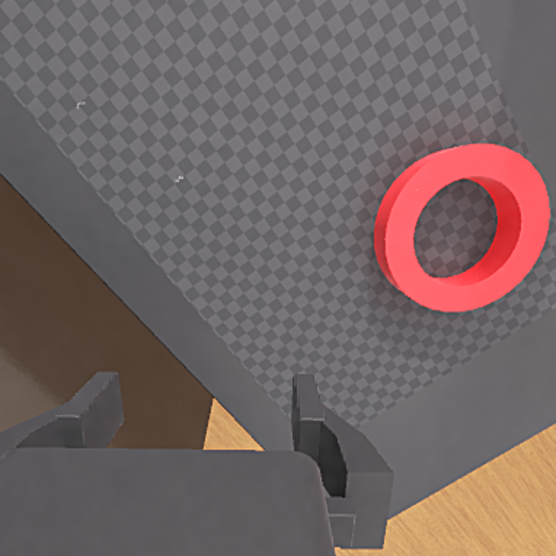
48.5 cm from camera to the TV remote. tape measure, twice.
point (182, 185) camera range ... 24.3 cm.
